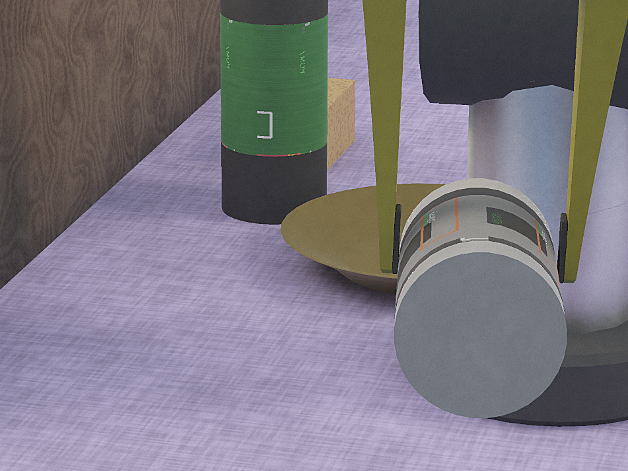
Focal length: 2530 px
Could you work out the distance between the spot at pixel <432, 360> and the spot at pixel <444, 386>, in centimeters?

1

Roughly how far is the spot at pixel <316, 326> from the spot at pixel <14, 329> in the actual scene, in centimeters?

15.1

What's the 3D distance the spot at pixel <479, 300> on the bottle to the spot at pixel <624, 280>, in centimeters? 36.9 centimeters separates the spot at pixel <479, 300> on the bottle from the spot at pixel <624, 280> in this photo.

36.9

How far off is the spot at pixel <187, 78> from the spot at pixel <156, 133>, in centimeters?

7.2

